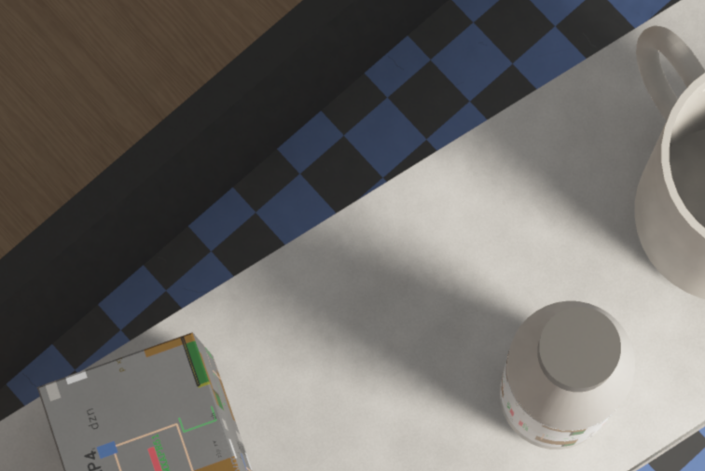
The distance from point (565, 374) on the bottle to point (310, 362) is 17.9 cm.
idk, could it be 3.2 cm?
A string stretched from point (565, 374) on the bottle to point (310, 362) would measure 17.9 cm.
